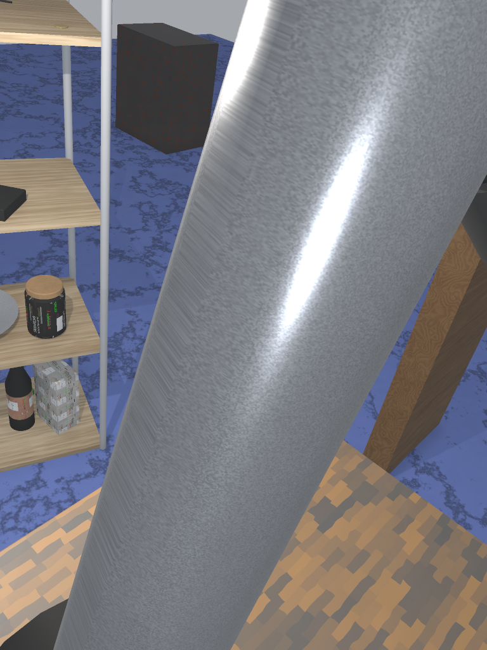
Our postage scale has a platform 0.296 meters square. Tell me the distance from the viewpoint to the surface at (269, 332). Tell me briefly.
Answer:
0.123 meters.
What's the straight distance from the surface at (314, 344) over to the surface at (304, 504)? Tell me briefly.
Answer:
0.06 meters or so.
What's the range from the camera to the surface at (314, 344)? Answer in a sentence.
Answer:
It's about 0.123 meters away.
